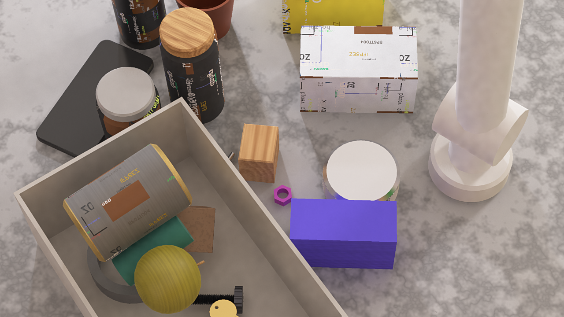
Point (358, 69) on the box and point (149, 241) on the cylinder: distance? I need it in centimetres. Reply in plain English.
They're about 30.9 centimetres apart.
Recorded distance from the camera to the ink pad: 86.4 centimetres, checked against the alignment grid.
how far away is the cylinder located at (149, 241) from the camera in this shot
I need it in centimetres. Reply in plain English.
116.6 centimetres or so.
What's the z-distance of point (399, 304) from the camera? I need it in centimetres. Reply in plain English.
Looks like 123.4 centimetres.
